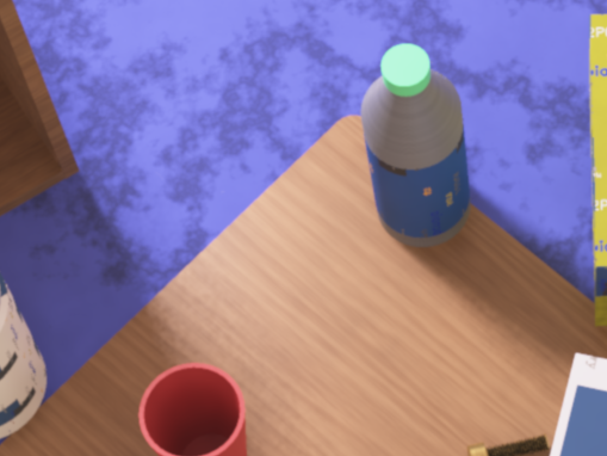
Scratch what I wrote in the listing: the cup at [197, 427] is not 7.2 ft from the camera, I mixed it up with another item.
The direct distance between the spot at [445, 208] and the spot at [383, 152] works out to 0.3 ft.
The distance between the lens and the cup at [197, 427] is 5.6 ft.
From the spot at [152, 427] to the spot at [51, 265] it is 0.6 ft.
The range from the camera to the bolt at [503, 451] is 5.5 ft.
